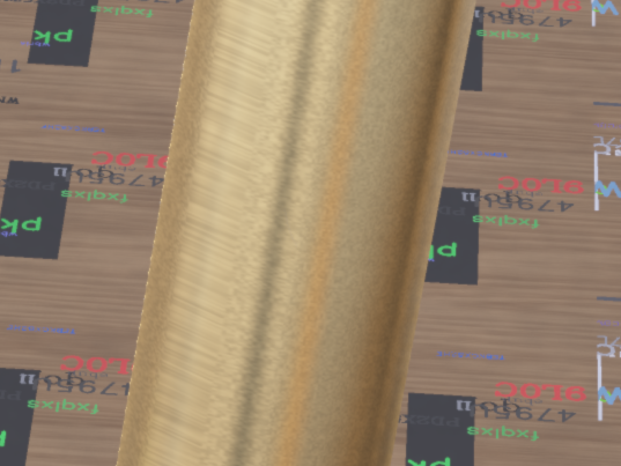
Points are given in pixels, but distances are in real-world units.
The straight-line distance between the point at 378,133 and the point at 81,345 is 88 in.
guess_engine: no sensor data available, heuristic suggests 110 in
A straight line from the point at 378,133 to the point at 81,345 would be 88 in long.
